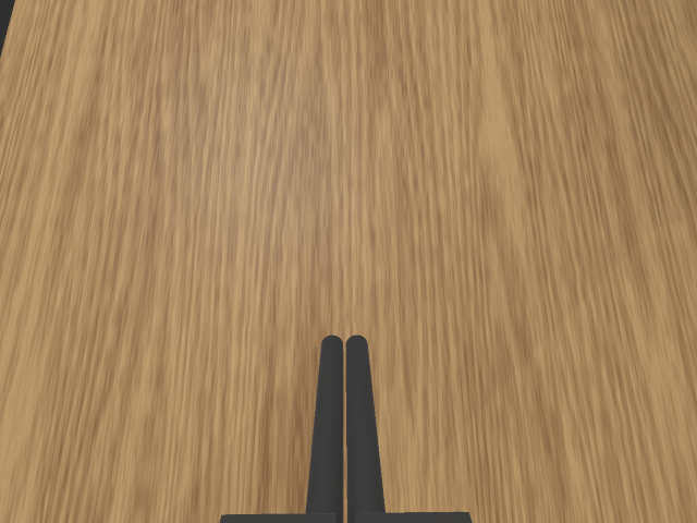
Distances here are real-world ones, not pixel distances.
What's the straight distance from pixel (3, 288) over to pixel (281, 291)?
15.6 centimetres.
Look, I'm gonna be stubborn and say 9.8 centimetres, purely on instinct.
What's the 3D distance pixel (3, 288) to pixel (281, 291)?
15.6 centimetres.
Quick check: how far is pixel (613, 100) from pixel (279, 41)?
22 centimetres.
